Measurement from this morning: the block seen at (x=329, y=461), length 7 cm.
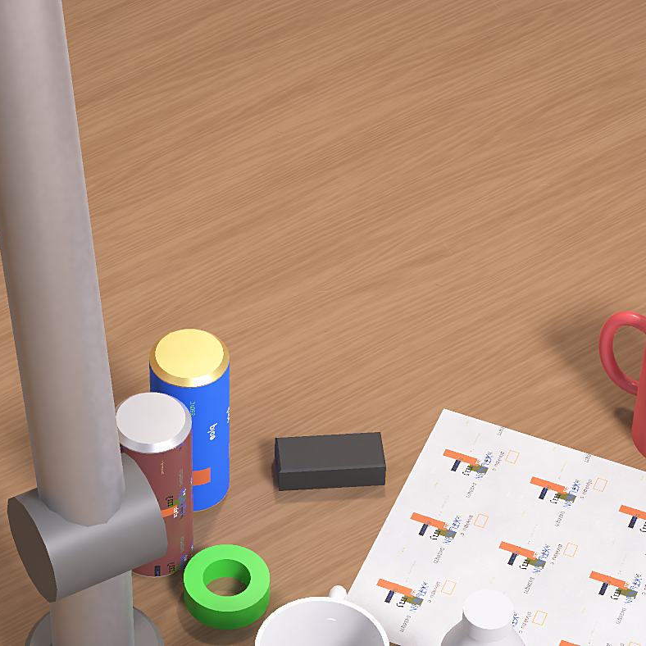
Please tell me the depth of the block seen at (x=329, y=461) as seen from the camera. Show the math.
Physical size ≈ 7.0 cm, as given
Edge pixels: (276, 464), (384, 458)
Size in pixels = √((384 - 276)² + (464 - 458)²) = 108 px
Focal length ≈ 2700 px
Depth = focal length × physical size / size in pixels = 2700 × 7.0 / 108 = 175.0 cm
